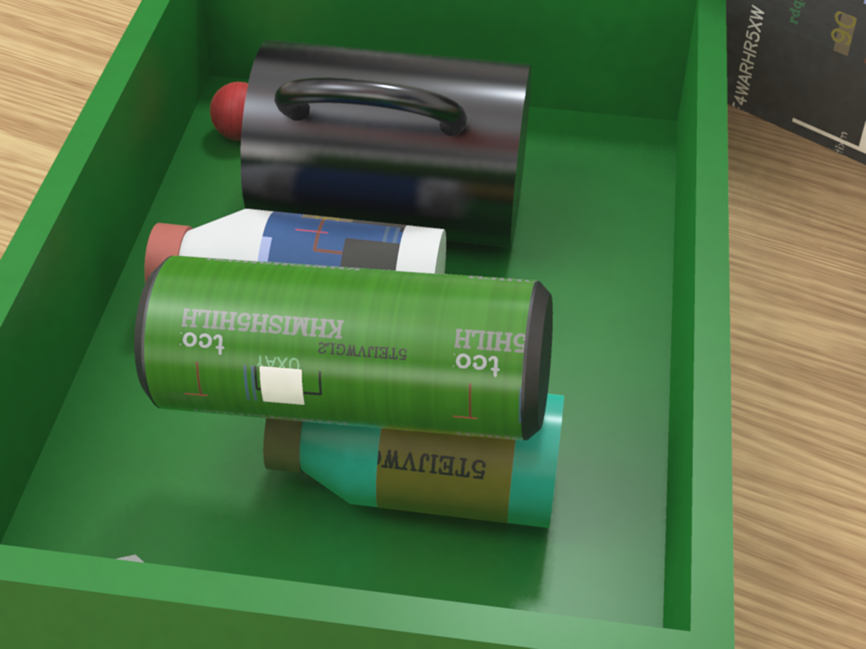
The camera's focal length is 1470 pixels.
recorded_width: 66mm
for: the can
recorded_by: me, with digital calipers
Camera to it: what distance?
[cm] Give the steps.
True size = 6.6 cm (as stated)
Edge pixels: (336, 424), (349, 267)
Size in pixels = √((349 - 336)² + (424 - 267)²) = 158 px
Depth = focal length · true size / size in pixels = 1470 · 6.6 / 158 = 61.4 cm
